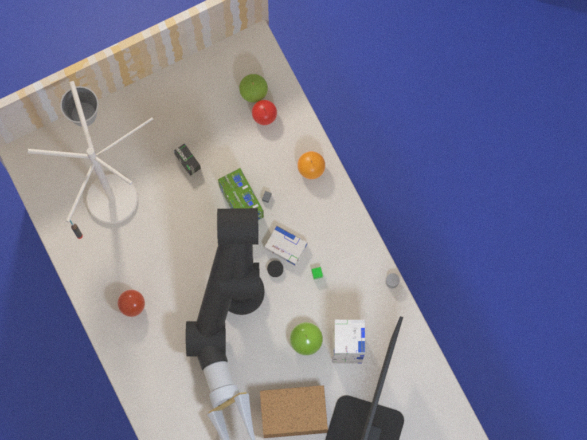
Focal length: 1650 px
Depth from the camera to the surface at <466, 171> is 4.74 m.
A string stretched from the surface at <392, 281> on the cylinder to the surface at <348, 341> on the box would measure 0.26 m.
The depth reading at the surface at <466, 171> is 4.74 m.
